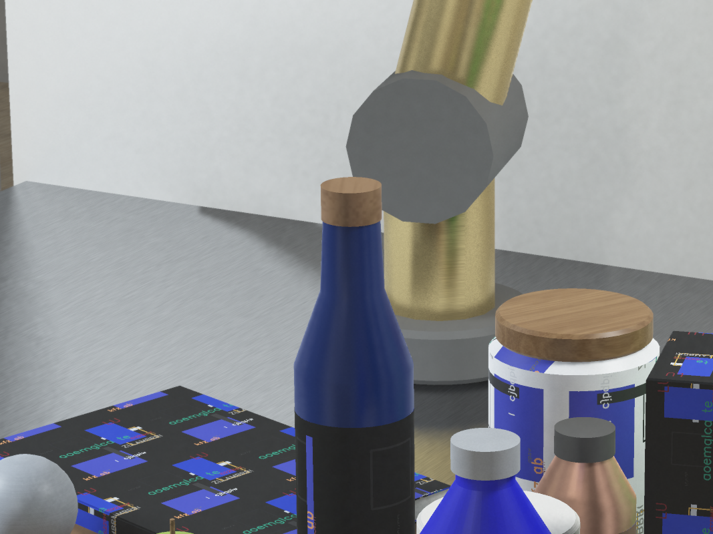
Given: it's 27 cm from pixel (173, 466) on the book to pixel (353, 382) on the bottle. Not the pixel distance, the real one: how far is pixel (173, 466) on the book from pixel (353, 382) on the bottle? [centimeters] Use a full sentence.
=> The straight-line distance between pixel (173, 466) on the book and pixel (353, 382) on the bottle is 27 centimetres.
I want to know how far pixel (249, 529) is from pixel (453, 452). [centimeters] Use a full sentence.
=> The straight-line distance between pixel (249, 529) and pixel (453, 452) is 37 centimetres.
